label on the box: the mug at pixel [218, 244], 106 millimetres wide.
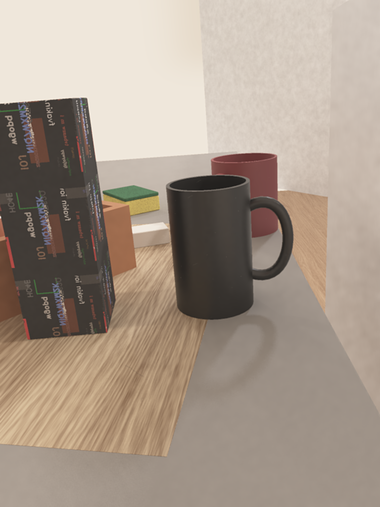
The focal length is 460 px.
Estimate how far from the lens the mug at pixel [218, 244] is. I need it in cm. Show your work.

Real size ≈ 10.6 cm (your figure)
Endpoints: (171, 251), (293, 239)
Apparent size = √((293 - 171)² + (251 - 239)²) = 123 px
Depth = focal length × real size / apparent size = 460 × 10.6 / 123 = 39.6 cm
